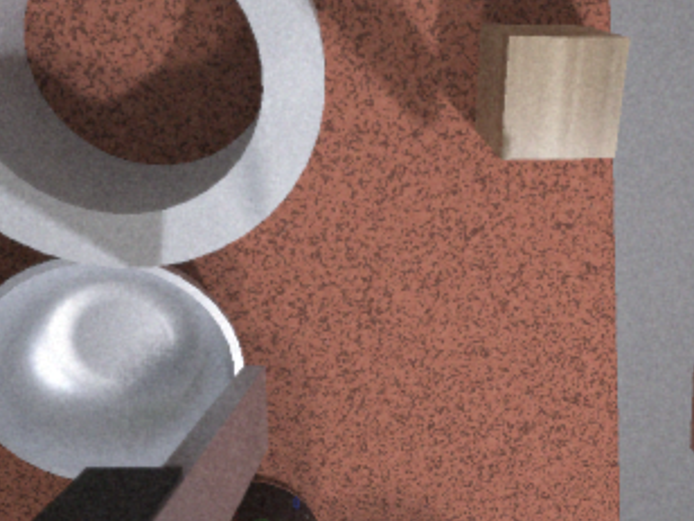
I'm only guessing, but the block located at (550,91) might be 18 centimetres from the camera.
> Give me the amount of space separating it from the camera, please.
About 20.3 centimetres.
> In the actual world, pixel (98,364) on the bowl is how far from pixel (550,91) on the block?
About 18.8 centimetres.
